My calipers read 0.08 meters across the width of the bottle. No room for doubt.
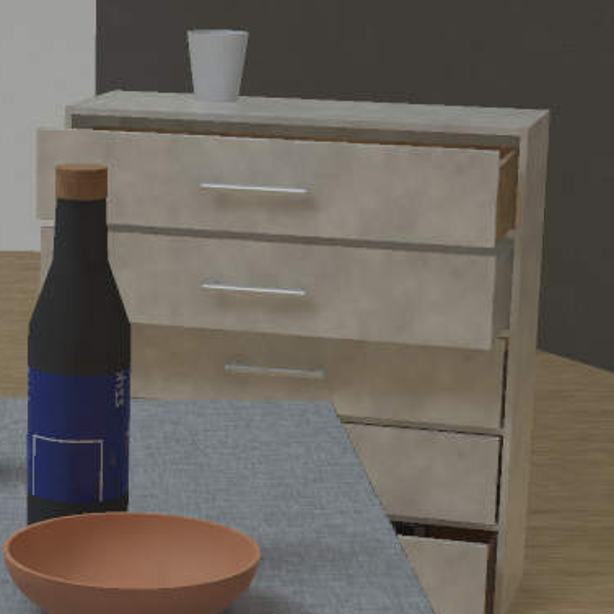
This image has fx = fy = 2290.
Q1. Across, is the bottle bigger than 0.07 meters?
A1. Yes

